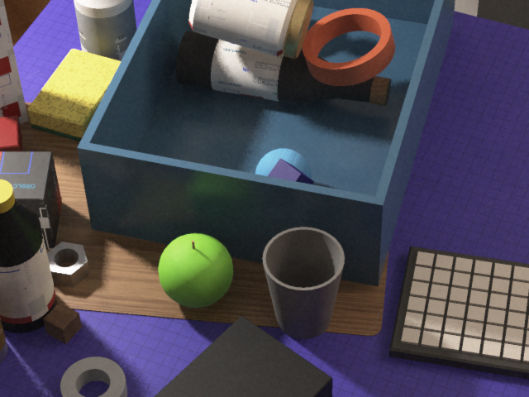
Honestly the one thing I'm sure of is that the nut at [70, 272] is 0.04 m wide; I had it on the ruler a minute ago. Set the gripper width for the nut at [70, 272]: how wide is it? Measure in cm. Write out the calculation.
True size = 4.0 cm (given)
No estimate is needed, so the answer is 4.0 cm.
